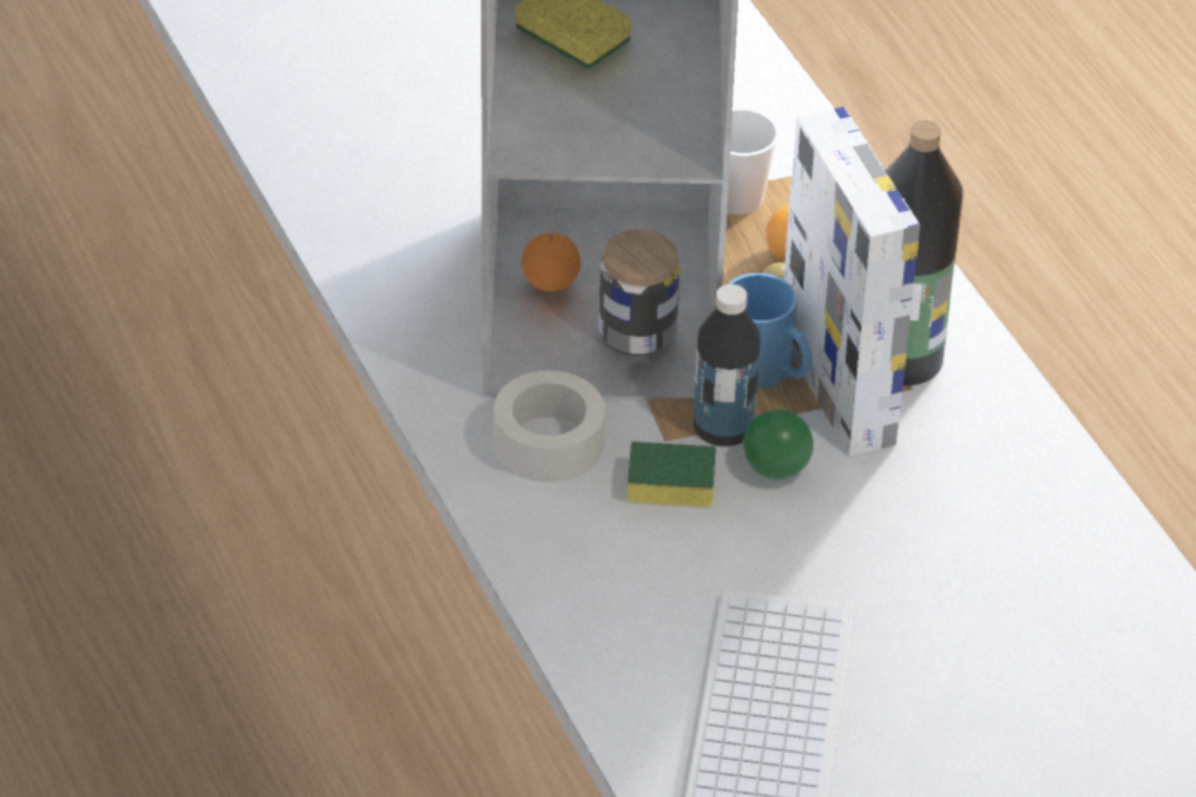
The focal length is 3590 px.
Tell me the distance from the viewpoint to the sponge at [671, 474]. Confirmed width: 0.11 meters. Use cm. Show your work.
True size ≈ 11.0 cm (as stated)
Opposite edges: (628, 471), (713, 476)
Size in pixels = √((713 - 628)² + (476 - 471)²) = 85 px
Distance from the camera = focal length · true size / size in pixels = 3590 · 11.0 / 85 = 464.6 cm
